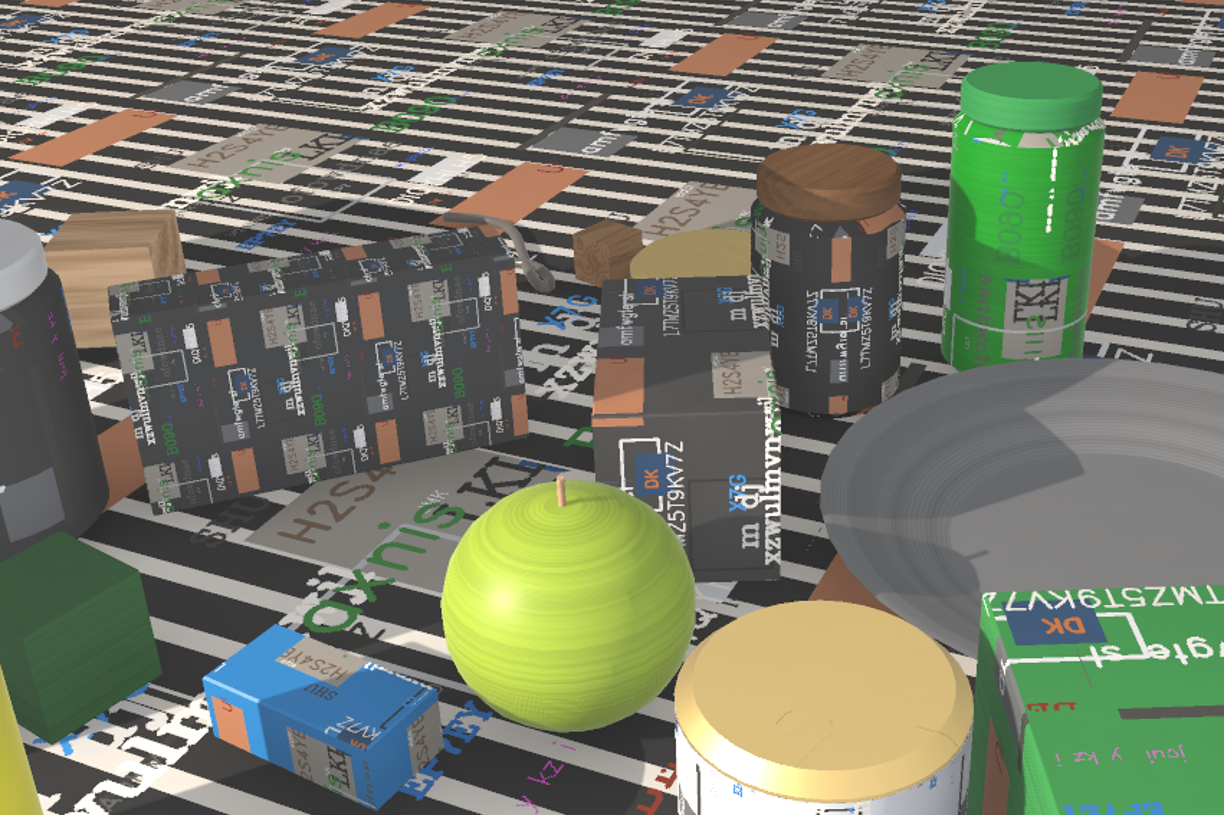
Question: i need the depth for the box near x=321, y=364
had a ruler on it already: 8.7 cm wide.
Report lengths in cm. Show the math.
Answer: Real size ≈ 8.7 cm (as stated)
Endpoints: (305, 255), (350, 473)
Apparent size = √((350 - 305)² + (473 - 255)²) = 223 px
Focal length ≈ 1510 px
Distance from the camera = focal length · real size / apparent size = 1510 · 8.7 / 223 = 58.9 cm
